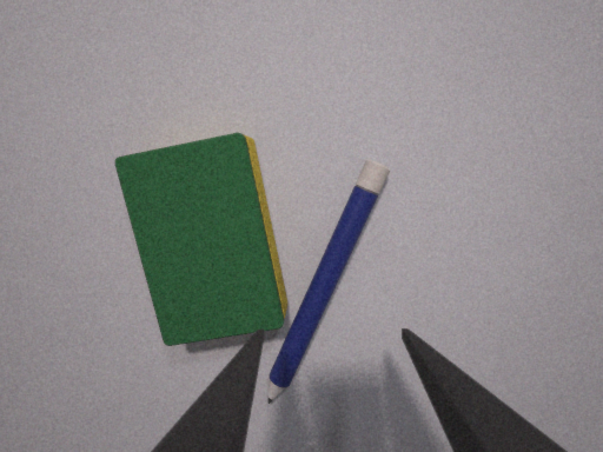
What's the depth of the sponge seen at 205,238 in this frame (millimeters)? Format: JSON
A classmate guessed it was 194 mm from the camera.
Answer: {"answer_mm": 155}
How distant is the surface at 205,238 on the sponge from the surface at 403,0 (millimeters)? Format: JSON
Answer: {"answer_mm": 142}
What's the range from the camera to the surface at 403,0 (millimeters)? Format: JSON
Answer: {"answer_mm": 160}
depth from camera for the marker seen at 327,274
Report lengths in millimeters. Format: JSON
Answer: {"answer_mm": 171}
